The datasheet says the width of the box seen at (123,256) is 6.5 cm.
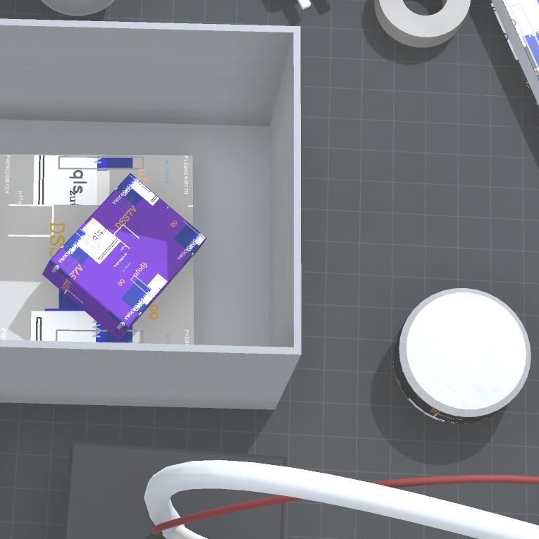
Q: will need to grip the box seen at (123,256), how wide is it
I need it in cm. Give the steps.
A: Physical size: about 6.5 cm (from the question)
No estimate is needed, so the answer is 6.5 cm.
